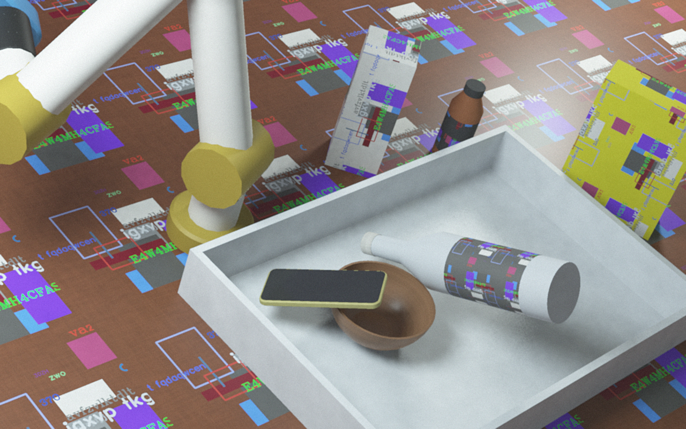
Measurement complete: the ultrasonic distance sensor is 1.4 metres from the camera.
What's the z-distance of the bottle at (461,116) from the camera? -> 2.17 metres
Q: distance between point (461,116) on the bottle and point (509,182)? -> 0.13 metres
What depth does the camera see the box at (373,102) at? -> 2.06 metres
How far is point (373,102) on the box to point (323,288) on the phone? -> 0.34 metres
